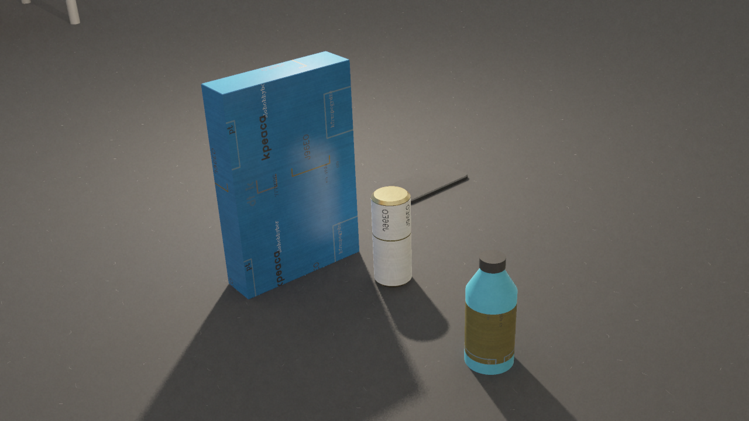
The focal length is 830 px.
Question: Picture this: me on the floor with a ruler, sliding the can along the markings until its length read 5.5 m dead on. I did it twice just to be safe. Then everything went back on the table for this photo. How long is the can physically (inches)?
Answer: It looks closer to 5.5in, so I'd double-check that 5.5 m.

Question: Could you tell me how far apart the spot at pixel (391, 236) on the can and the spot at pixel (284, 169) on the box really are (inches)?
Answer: 6.6in

